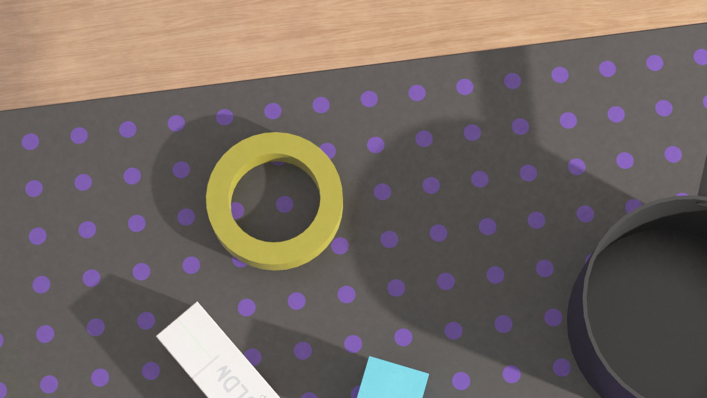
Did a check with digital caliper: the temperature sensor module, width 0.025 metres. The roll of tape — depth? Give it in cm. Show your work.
Actual size: about 11.2 cm
Edge pixels: (206, 201), (342, 201)
Size in pixels = 342 - 206 = 136 px
Focal length: about 1360 px
Depth = focal length * actual size / size in pixels = 1360 * 11.2 / 136 = 112.0 cm
